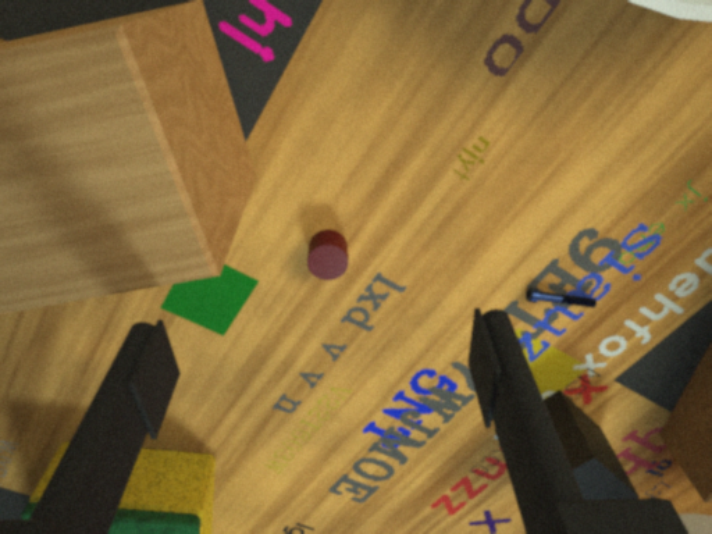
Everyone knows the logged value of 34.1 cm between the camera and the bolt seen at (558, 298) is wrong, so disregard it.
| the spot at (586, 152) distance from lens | 17.6 cm |
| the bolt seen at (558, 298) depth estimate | 20.3 cm |
